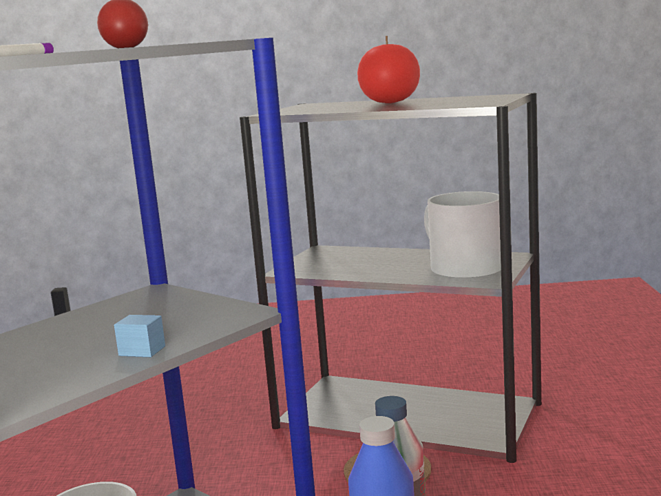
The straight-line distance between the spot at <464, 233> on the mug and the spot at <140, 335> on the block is 436 mm.
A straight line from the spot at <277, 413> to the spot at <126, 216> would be 2467 mm long.
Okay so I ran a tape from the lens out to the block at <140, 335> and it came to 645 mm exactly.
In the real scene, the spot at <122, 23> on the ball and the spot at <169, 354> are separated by 270 mm, point to point.
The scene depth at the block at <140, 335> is 645 mm.
